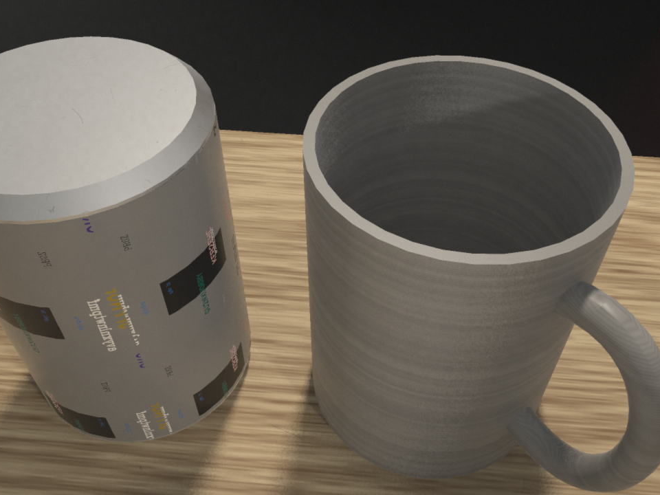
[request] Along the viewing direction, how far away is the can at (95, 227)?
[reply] 15 centimetres.
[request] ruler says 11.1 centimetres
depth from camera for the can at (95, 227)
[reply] 11.1 centimetres.
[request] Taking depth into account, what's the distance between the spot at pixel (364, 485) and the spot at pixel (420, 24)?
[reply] 117 centimetres.
